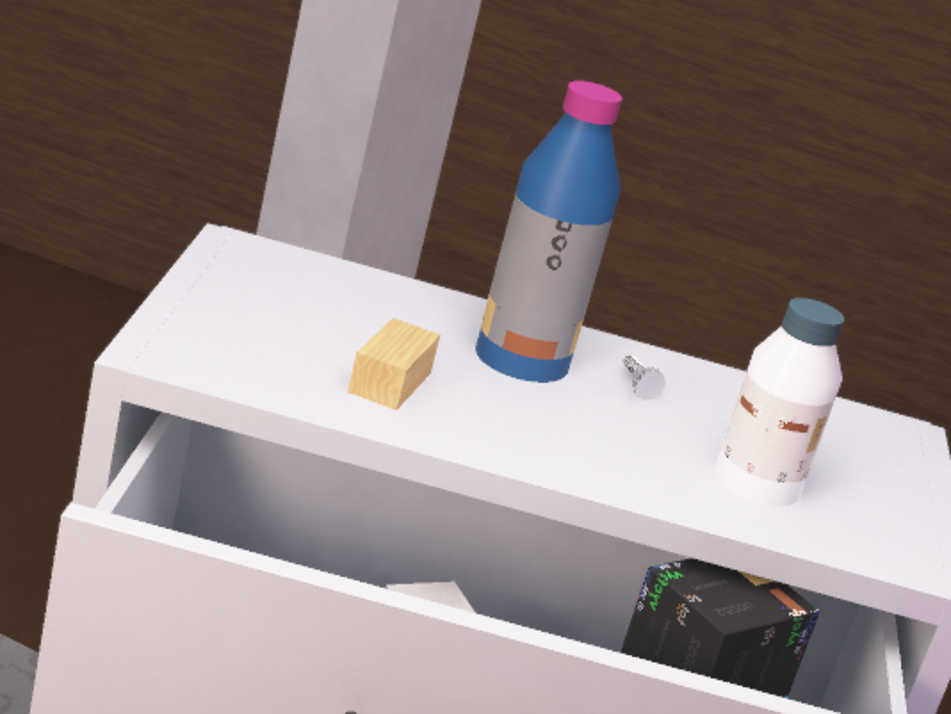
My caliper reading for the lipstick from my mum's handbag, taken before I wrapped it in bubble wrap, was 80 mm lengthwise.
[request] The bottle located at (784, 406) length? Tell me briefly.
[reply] The overall length of the bottle located at (784, 406) works out to 112 mm.
